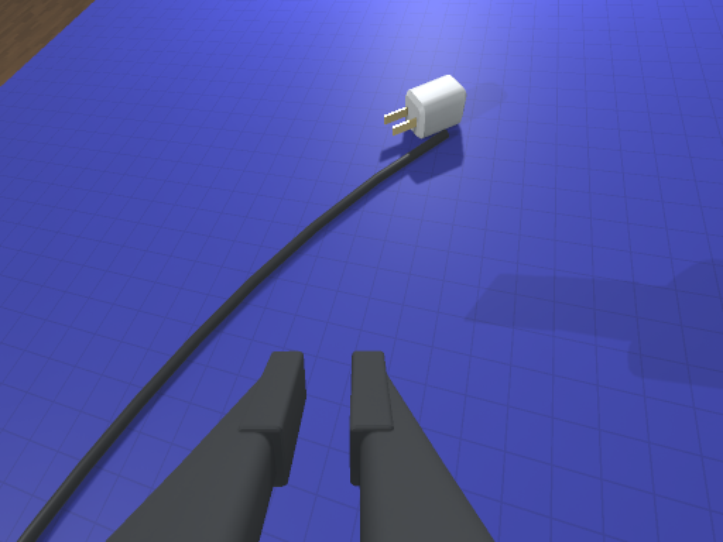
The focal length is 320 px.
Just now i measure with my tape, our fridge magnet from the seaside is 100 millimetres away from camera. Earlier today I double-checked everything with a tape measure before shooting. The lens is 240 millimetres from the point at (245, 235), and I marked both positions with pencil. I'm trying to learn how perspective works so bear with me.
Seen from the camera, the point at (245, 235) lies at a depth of 240 millimetres.
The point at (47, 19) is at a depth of 2053 millimetres.
